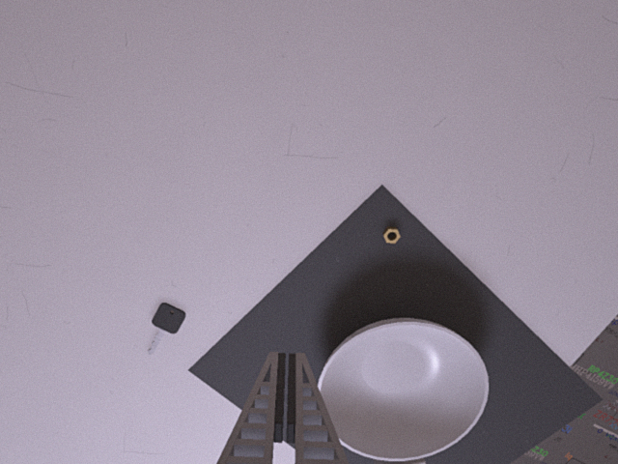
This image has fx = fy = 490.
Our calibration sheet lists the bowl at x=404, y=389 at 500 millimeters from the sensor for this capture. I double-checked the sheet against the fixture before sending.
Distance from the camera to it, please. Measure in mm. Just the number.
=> 500
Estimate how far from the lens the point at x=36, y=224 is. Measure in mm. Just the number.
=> 428
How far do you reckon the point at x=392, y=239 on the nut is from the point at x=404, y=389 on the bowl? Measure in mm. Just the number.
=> 165
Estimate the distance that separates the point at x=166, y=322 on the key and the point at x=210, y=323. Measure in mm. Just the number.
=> 43
